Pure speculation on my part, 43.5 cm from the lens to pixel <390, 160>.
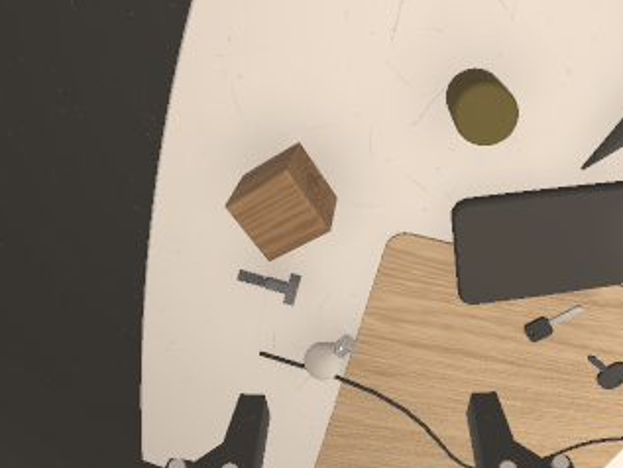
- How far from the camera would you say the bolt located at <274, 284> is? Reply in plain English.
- The camera sees the bolt located at <274, 284> at a depth of 28.6 cm.
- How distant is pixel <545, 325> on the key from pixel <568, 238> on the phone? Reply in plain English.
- Taking depth into account, pixel <568, 238> on the phone and pixel <545, 325> on the key are 7.3 cm apart.
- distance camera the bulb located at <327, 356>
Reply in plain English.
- The camera sees the bulb located at <327, 356> at a depth of 30.3 cm.
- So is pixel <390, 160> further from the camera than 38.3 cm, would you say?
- No
